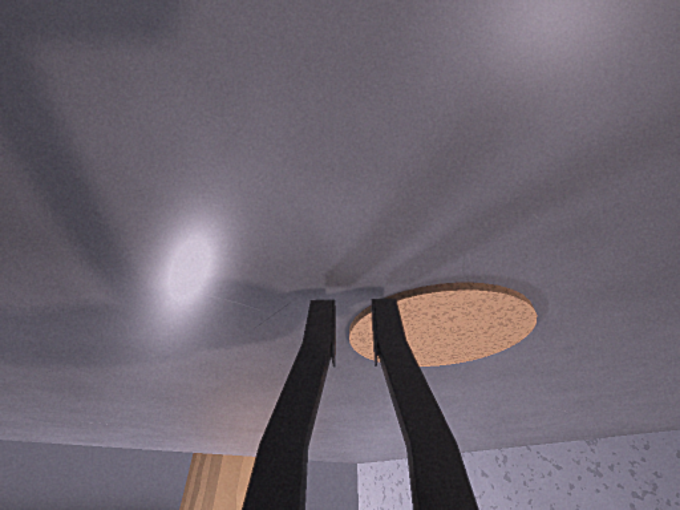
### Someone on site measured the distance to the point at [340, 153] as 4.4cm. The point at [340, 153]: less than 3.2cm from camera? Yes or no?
No.

